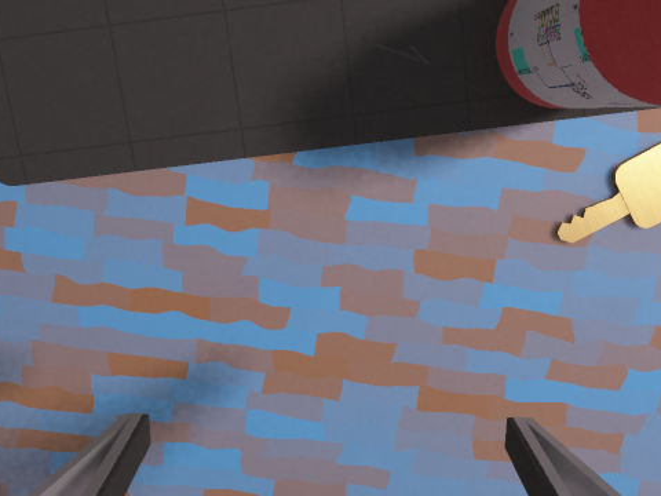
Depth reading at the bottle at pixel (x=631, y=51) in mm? The camera is 127 mm from the bottle at pixel (x=631, y=51).
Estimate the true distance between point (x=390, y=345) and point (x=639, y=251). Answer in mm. My estimate is 92 mm.
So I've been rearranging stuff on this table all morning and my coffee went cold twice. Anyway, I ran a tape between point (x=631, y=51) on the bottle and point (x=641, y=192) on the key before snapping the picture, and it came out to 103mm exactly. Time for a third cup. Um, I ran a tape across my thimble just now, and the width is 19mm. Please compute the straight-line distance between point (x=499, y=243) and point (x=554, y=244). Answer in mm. Straight line: 19 mm.
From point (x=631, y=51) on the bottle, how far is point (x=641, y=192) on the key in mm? 103 mm
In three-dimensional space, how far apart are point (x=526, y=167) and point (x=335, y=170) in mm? I get 65 mm.
